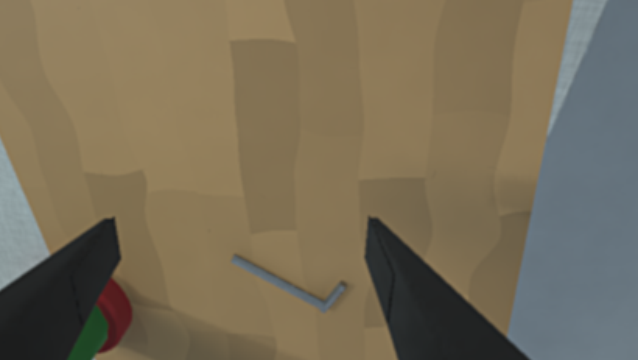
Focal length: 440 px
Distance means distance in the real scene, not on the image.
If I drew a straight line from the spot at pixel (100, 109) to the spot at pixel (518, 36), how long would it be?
240 mm
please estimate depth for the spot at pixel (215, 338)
355 mm
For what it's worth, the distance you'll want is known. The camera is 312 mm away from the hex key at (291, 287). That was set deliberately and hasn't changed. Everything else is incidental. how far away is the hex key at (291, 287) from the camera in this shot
312 mm
